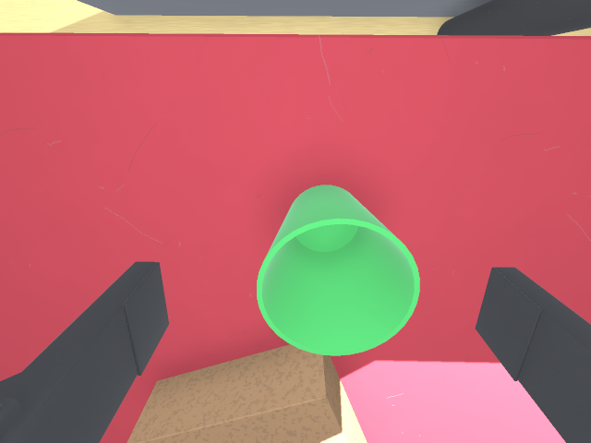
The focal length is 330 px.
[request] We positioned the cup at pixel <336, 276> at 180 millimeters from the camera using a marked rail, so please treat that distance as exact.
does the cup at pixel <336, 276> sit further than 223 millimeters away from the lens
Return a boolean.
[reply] false
